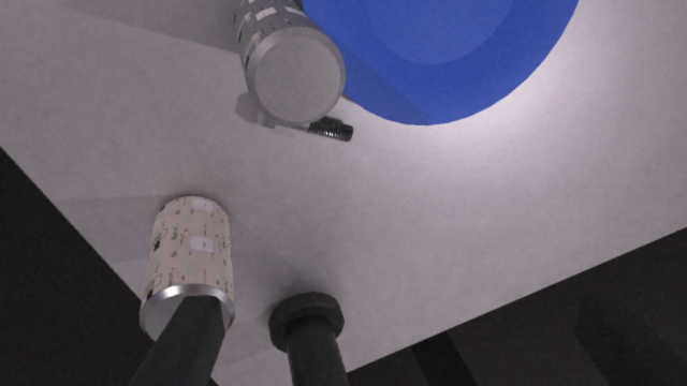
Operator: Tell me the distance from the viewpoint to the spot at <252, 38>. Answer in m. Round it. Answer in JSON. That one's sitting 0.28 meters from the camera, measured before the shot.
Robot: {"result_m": 0.28}
